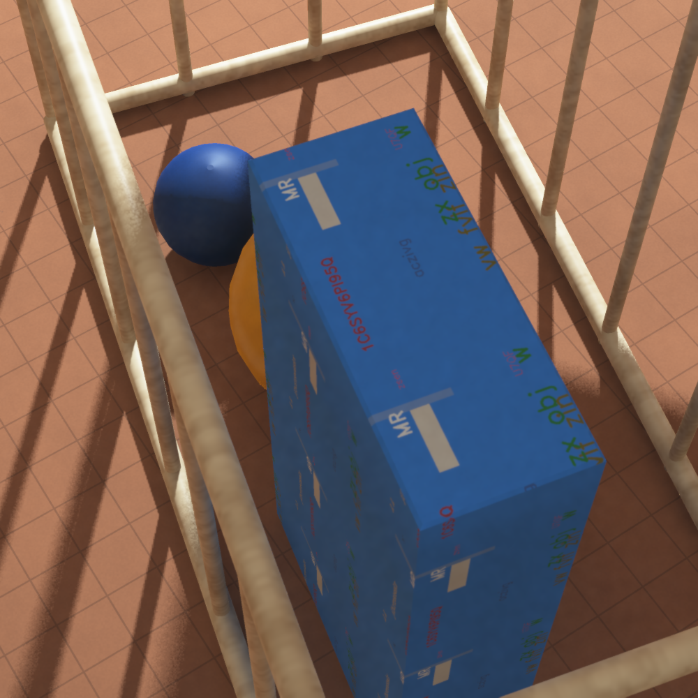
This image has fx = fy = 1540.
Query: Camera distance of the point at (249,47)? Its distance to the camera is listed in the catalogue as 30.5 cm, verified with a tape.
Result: 30.5 cm.
